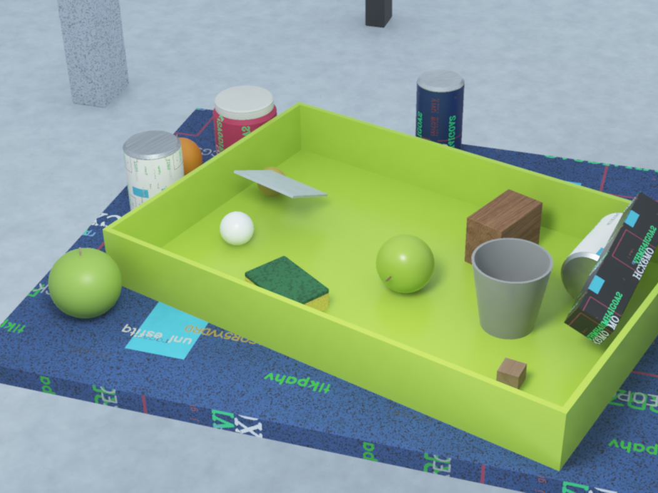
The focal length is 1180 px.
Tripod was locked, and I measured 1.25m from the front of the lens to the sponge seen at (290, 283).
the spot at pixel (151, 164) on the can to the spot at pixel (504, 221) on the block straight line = 0.4m
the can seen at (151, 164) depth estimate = 1.35m
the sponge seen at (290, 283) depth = 1.25m
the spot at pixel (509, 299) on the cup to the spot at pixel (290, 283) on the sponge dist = 0.24m
